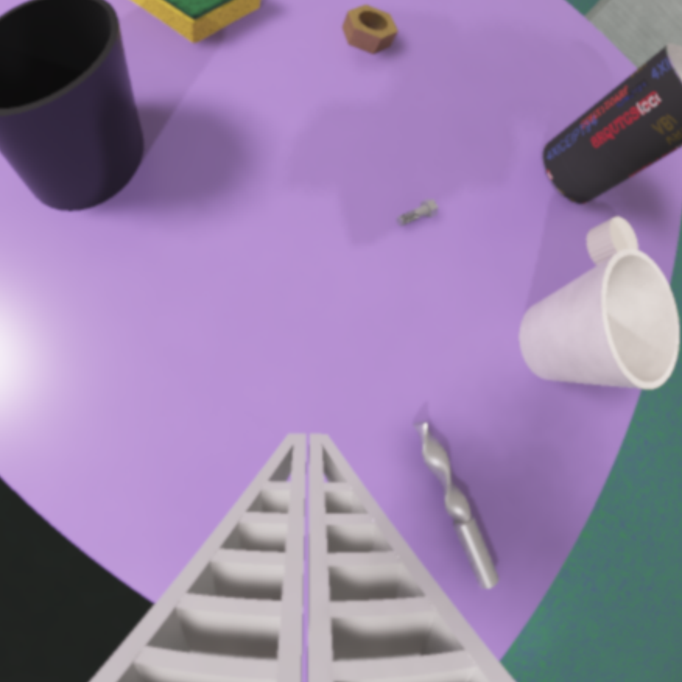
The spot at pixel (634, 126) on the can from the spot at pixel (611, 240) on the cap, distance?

8.3 centimeters

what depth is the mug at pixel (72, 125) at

12.9 centimeters

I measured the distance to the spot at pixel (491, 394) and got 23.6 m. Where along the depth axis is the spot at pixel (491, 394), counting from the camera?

23.6 m can't be right. It looks like about 23.6 centimeters.

